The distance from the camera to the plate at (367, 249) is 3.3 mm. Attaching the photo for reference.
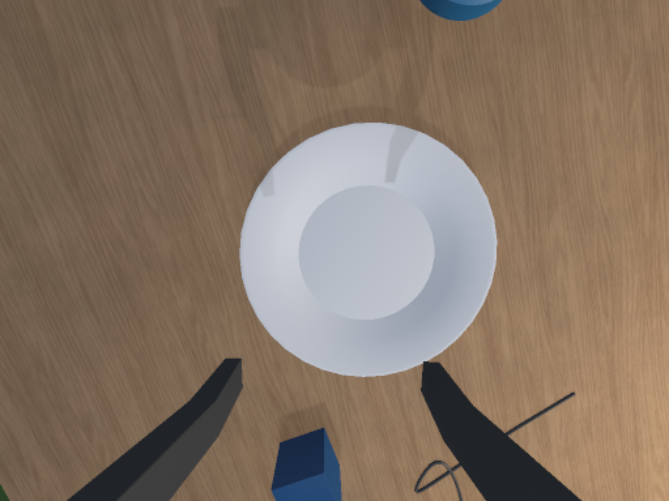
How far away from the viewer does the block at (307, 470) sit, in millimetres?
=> ~230 mm
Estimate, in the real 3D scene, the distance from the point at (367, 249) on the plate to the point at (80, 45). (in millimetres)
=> ~276 mm
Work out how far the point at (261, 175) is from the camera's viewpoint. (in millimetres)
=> ~229 mm
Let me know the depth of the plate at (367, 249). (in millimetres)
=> That 3.3 mm doesn't fit this picture. I'd estimate 238 mm.
